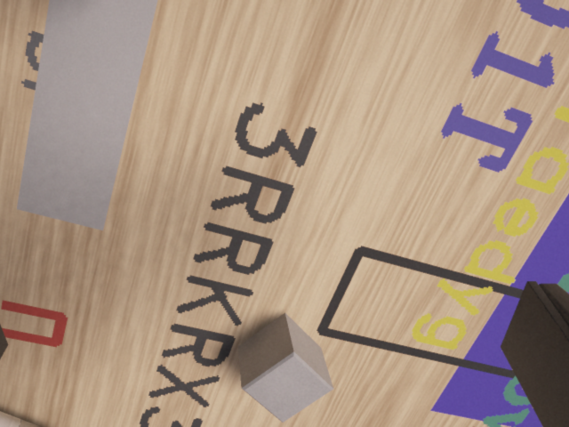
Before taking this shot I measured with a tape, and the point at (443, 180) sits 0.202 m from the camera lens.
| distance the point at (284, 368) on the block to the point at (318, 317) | 0.034 m |
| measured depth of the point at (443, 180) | 0.202 m |
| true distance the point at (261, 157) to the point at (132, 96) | 0.052 m |
